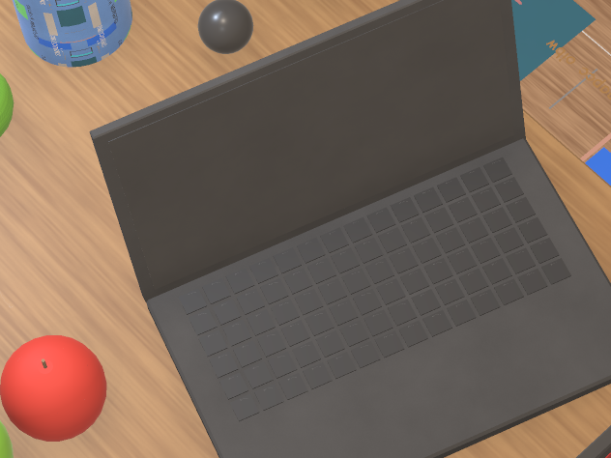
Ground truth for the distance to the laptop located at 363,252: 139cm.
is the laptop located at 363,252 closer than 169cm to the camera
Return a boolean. True
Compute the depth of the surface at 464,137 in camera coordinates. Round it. 140cm.
